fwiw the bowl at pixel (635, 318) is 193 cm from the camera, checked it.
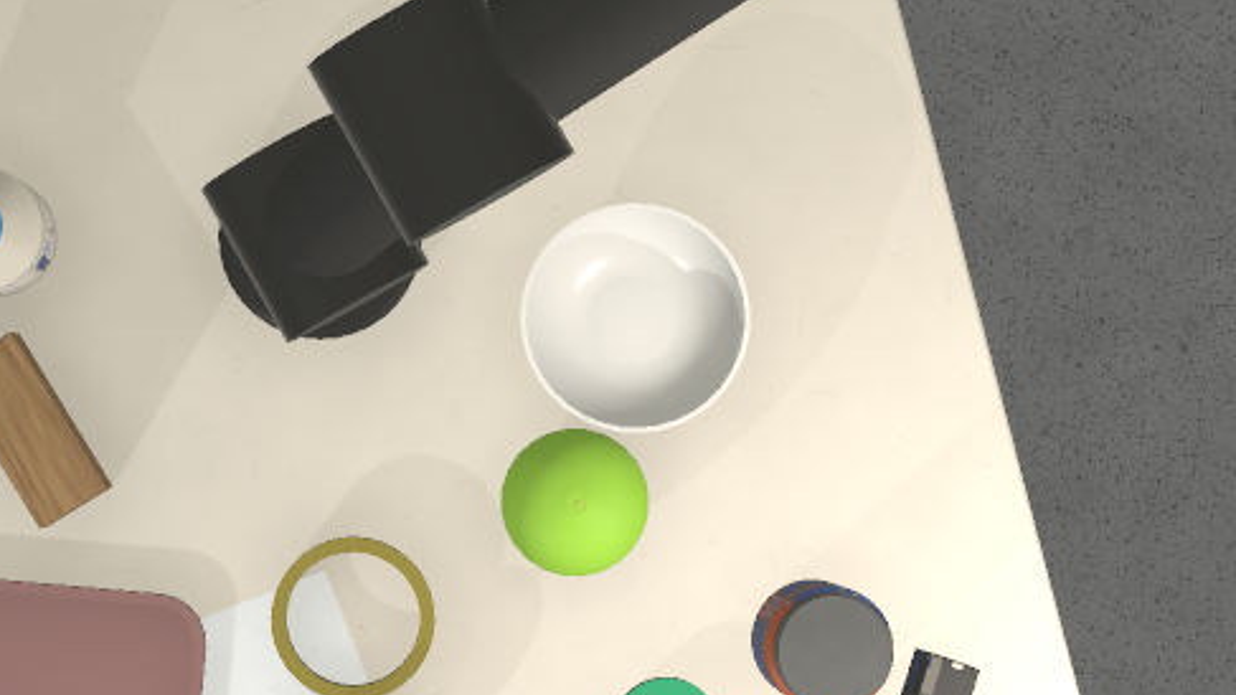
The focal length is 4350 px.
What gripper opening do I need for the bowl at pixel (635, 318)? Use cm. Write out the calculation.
Depth = 193.0 cm (as stated)
Edge pixels: (554, 237), (714, 396)
Span in the image = √((714 − 554)² + (396 − 237)²) = 226 px
True span = depth × span in the image / focal length = 193.0 × 226 / 4350 = 10.0 cm
